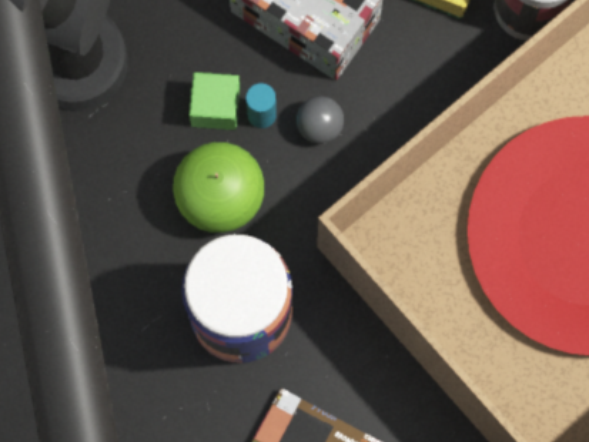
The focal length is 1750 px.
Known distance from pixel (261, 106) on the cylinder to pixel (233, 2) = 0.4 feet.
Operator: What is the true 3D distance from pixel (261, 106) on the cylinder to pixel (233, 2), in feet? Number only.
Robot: 0.4
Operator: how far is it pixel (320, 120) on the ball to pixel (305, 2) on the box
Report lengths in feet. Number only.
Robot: 0.4
